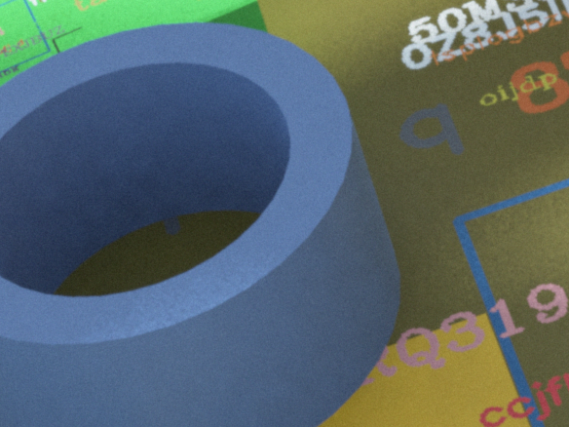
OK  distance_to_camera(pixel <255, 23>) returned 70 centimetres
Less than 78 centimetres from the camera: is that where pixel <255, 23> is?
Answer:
yep
